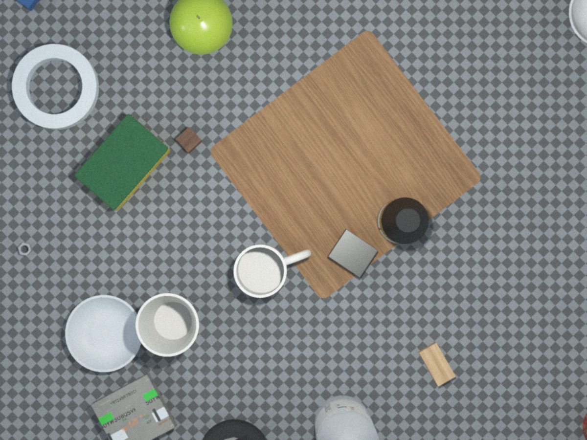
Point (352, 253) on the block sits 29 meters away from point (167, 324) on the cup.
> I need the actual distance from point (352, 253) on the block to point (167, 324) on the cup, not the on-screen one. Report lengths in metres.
29 meters can't be right. It looks like about 0.27 meters.
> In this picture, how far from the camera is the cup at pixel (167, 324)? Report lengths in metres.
1.8 meters
